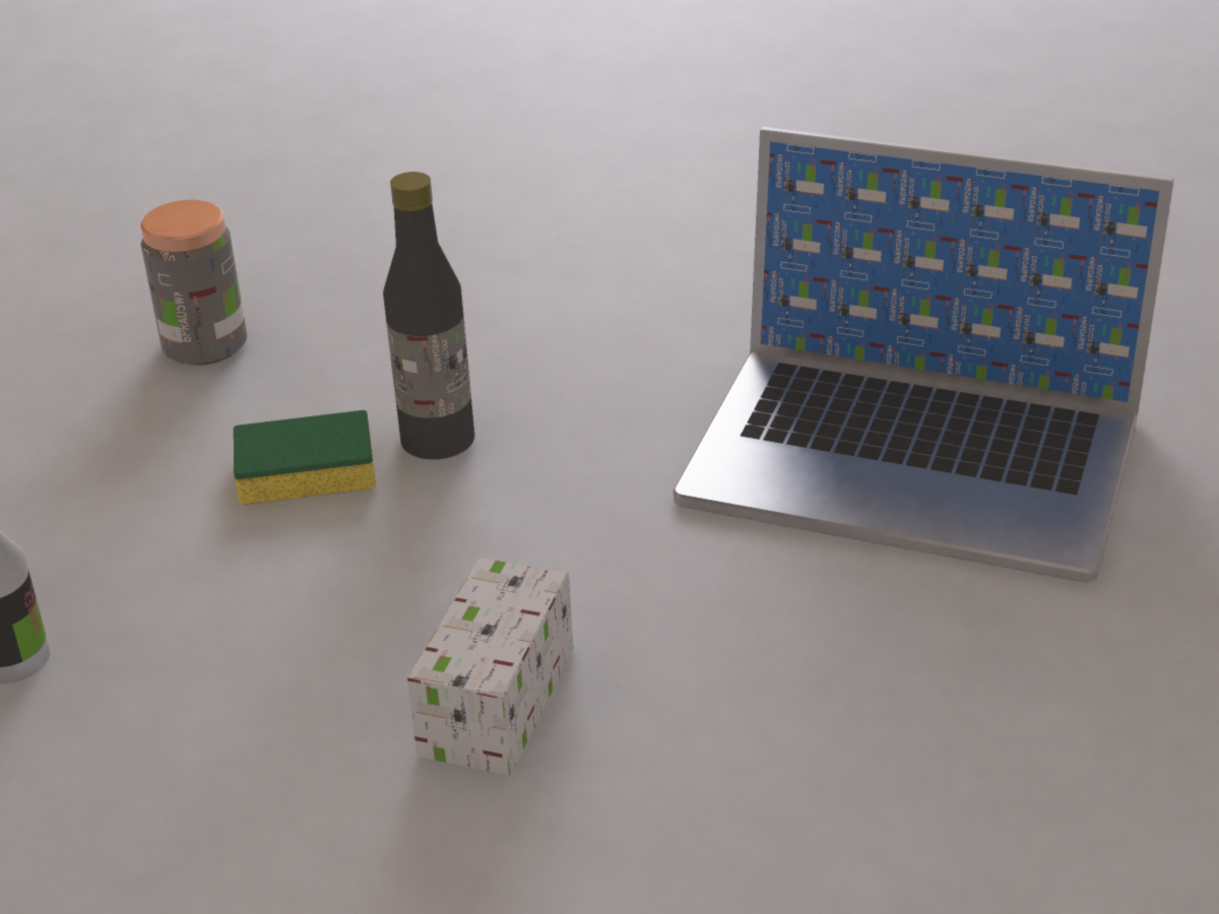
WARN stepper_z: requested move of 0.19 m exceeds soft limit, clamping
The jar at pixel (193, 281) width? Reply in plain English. That'd be about 0.07 m.
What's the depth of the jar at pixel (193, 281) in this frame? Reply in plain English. 1.62 m from the camera.
